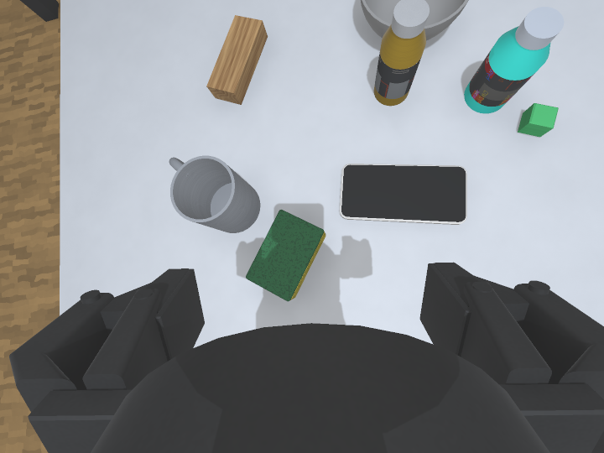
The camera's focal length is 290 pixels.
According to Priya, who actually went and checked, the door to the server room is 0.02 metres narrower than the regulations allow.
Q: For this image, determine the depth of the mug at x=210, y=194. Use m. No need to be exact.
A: Roughly 0.36 metres from the viewpoint.
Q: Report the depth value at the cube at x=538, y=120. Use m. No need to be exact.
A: 0.31 metres from the camera.
